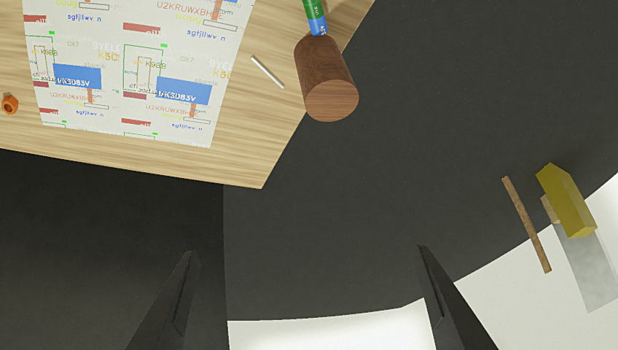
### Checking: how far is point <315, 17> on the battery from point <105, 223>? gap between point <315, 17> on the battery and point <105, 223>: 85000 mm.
About 601 mm, going by the photo. Is 85000 mm a typo?

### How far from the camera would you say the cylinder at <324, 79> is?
about 210 mm

